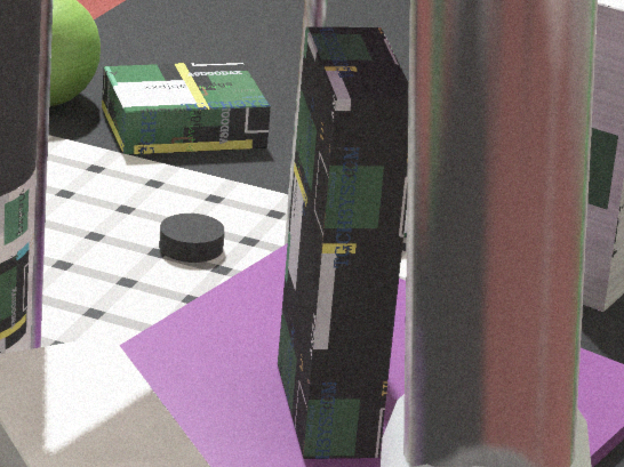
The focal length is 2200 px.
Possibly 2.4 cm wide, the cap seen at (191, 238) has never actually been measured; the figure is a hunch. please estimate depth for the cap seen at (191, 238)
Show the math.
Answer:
True span ≈ 3.5 cm
Endpoints: (159, 238), (223, 238)
Span in pixels = 223 - 159 = 64 px
Distance from the camera = focal length * true span / span in pixels = 2200 * 3.5 / 64 = 120.3 cm
